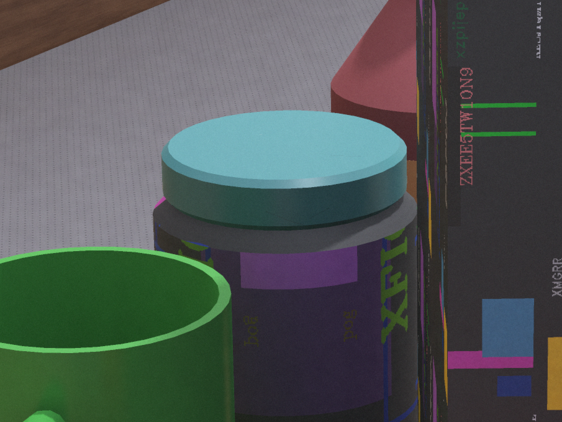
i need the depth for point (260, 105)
4243mm
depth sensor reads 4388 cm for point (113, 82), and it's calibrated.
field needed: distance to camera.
I think there's been a mix-up: it looks like 4388mm, not 4388 cm.
